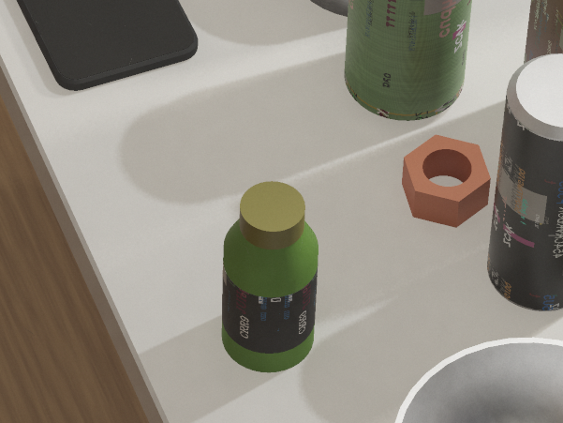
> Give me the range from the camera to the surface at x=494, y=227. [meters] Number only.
1.61
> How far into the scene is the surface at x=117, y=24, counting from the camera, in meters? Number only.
1.73
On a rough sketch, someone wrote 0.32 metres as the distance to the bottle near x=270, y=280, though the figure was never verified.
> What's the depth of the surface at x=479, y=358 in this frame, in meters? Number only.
1.56
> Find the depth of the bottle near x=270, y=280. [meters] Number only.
1.55
